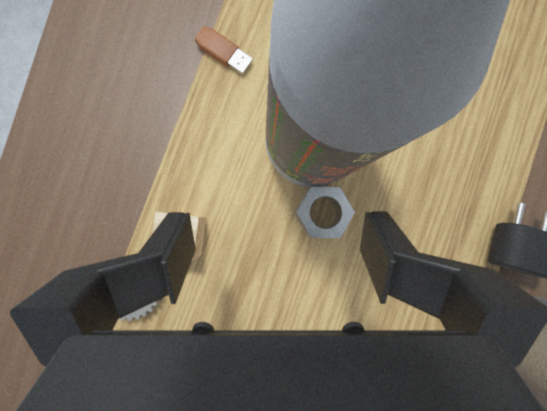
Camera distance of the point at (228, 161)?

roughly 209 millimetres

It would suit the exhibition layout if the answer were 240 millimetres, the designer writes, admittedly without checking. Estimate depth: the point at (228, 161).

roughly 209 millimetres

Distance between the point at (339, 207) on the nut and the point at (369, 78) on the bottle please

roughly 130 millimetres

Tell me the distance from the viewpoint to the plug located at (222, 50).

roughly 205 millimetres

